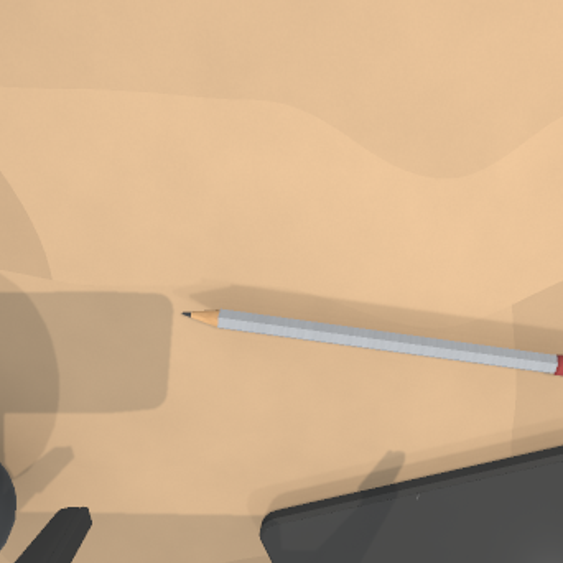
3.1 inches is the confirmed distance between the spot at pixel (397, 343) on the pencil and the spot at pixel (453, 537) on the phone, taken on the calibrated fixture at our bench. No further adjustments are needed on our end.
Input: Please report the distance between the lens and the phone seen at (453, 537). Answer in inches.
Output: Roughly 7.1 inches.
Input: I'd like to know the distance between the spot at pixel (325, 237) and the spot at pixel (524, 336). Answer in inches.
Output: Roughly 2.6 inches.
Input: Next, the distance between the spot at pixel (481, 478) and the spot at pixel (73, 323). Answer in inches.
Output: Roughly 5.5 inches.
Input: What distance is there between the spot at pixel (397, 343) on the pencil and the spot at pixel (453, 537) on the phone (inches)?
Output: 3.1 inches.
